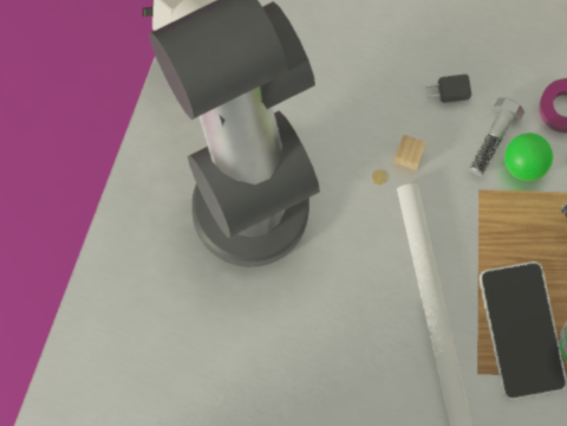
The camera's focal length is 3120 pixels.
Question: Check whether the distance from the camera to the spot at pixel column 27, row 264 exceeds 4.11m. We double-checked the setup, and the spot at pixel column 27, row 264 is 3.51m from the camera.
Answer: no

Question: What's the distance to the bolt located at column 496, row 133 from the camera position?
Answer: 2.98m

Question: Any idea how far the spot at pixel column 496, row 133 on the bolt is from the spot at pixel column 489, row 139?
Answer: 0.01m

